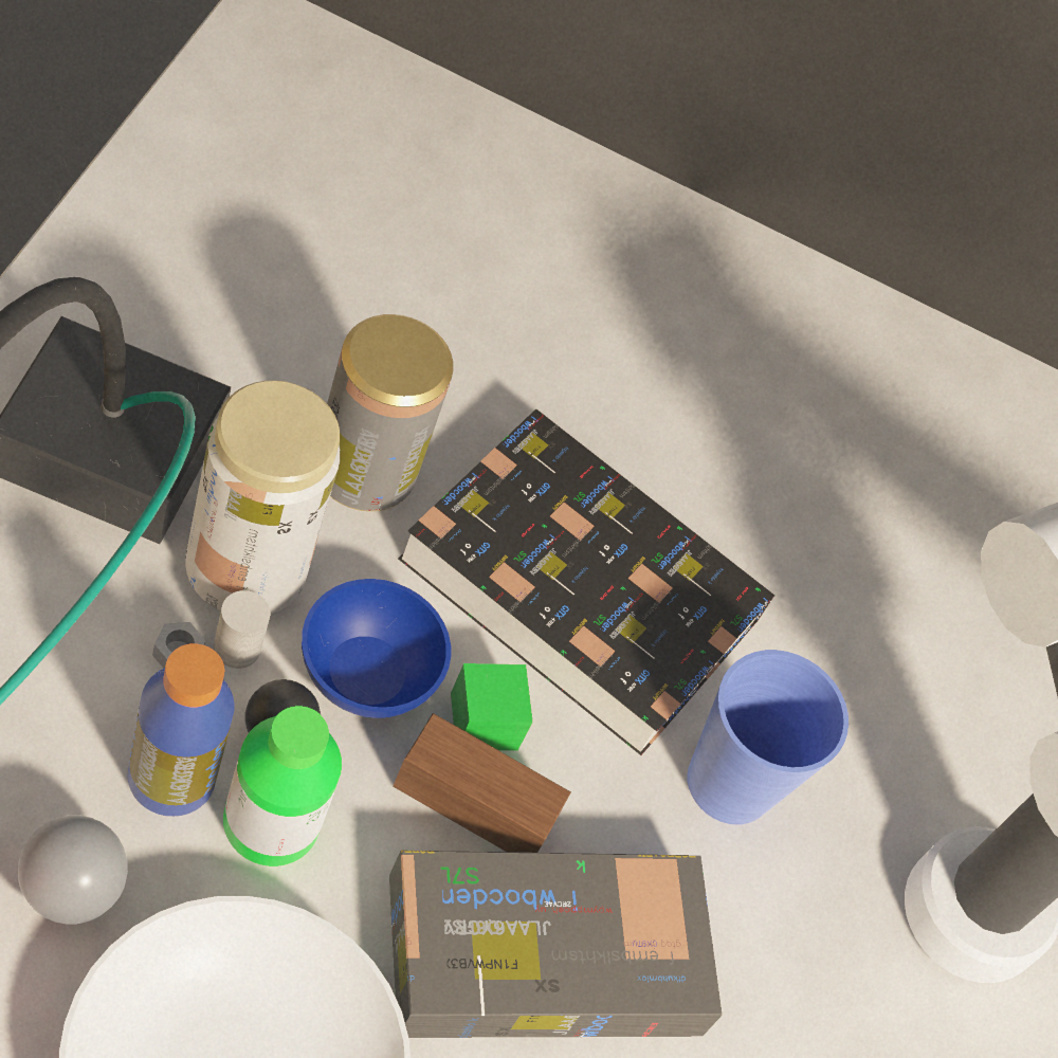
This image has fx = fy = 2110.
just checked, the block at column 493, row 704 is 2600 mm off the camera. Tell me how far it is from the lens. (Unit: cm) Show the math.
Depth = 260.0 cm, as given
Answer: 260.0 cm
